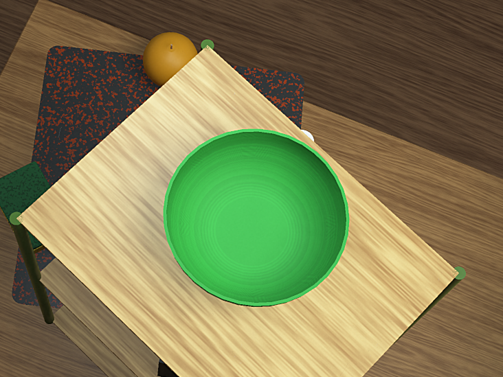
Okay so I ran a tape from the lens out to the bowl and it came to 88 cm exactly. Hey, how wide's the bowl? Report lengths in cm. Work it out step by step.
Depth ≈ 88.0 cm, as given
Edges: (174, 257), (337, 176)
Apparent size = √((337 − 174)² + (257 − 176)²) = 182 px
Focal length ≈ 1100 px
Physical size = depth × apparent size ÷ focal length = 88.0 × 182 ÷ 1100 = 14.6 cm
